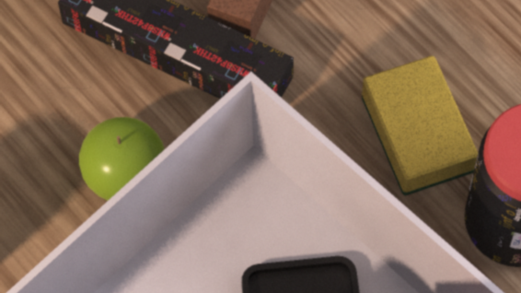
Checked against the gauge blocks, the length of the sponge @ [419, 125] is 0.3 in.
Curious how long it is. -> That 0.3 in doesn't fit this picture. I'd estimate 0.3 feet.
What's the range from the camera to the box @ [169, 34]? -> 4.9 feet
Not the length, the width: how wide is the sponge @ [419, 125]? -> 0.2 feet
